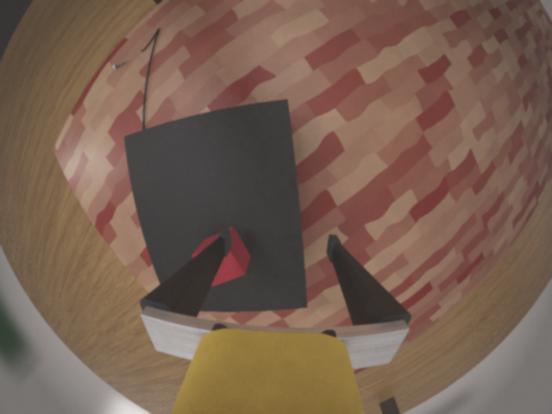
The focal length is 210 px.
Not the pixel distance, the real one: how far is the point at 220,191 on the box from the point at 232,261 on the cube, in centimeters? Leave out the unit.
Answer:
6.2
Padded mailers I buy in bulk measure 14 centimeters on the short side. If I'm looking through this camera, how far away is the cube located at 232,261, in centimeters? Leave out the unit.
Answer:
16.5
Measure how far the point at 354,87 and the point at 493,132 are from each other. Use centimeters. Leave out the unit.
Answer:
30
